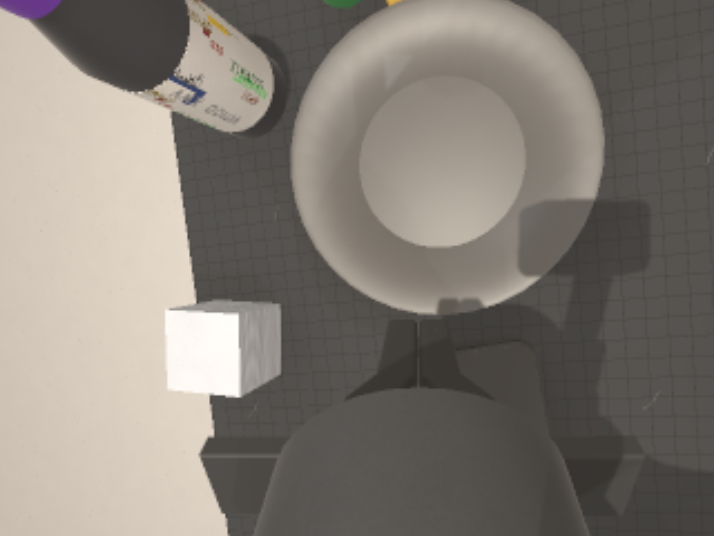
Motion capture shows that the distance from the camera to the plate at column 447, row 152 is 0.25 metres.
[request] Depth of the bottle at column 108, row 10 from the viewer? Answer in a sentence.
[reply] The bottle at column 108, row 10 sits 0.18 metres from the camera.
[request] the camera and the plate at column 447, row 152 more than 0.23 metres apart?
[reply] Yes
